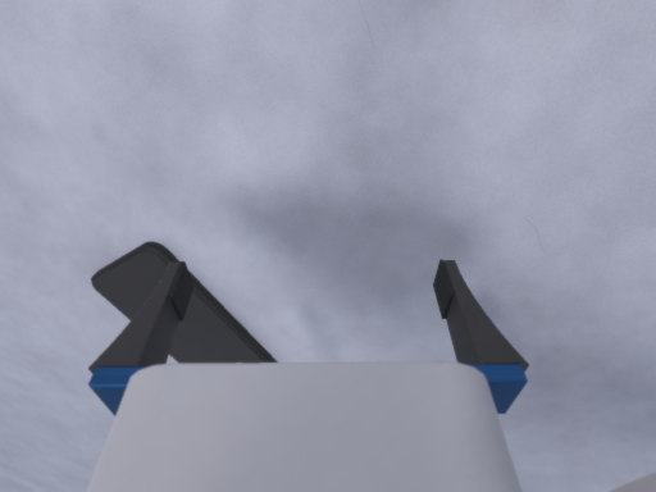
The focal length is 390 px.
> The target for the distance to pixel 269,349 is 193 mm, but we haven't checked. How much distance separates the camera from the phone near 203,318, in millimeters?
approximately 250 mm
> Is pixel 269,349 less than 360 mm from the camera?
yes
